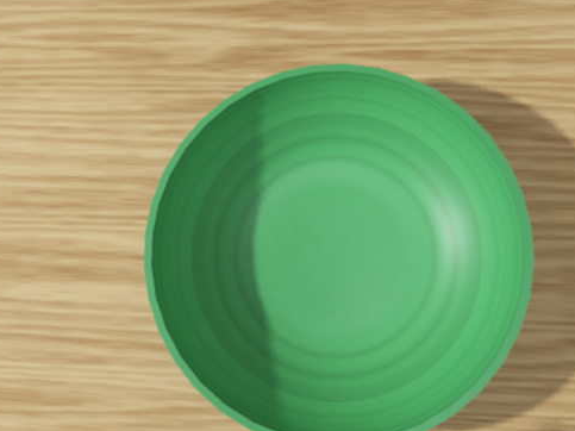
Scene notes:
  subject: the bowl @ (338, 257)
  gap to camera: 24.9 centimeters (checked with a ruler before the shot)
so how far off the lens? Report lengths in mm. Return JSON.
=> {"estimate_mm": 249}
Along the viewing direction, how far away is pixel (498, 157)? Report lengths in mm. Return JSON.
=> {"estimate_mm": 219}
